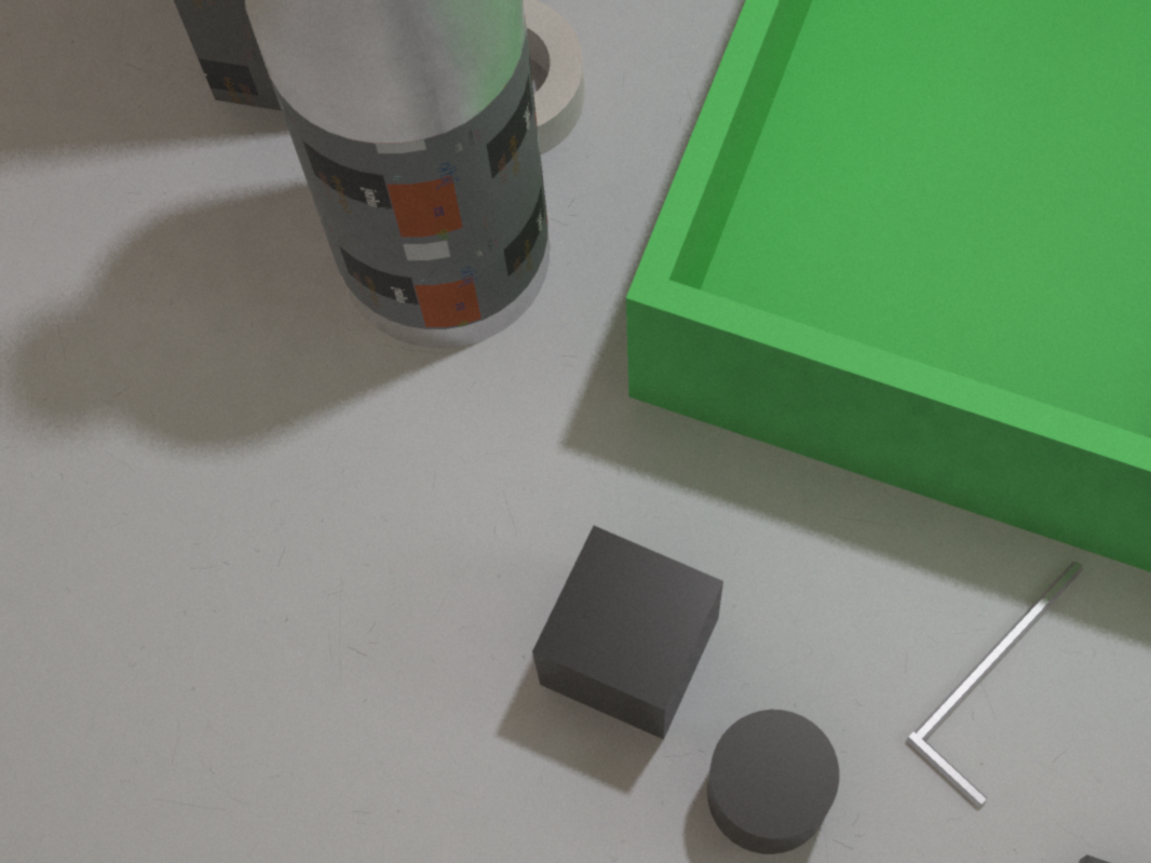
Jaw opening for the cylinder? Width-wise, the cylinder comes in at 0.036 meters.
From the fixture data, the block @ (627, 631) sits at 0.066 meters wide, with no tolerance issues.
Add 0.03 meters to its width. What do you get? It works out to 0.096 meters.
